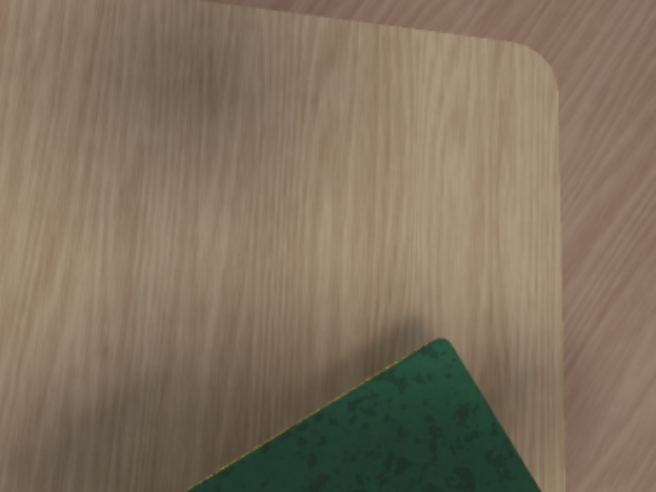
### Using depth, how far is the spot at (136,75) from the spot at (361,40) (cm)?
7.6 centimetres

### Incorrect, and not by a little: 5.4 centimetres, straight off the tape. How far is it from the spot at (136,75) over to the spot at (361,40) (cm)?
5.4 centimetres

